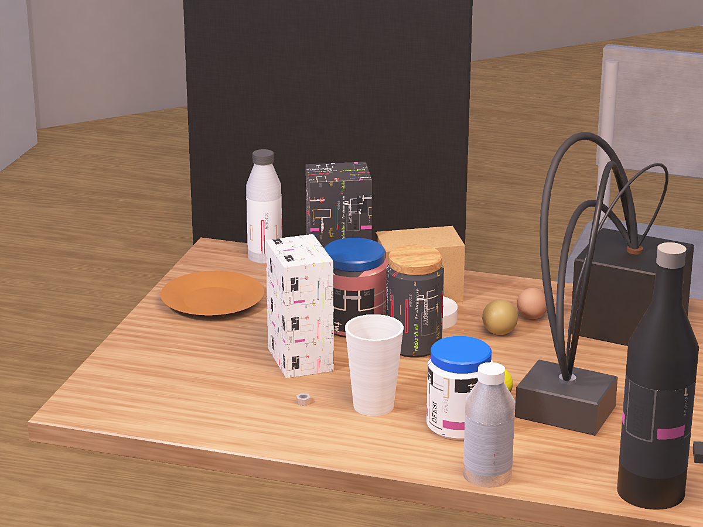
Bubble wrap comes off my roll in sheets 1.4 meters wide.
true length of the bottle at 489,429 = 0.15 meters
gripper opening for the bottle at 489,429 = 0.05 meters
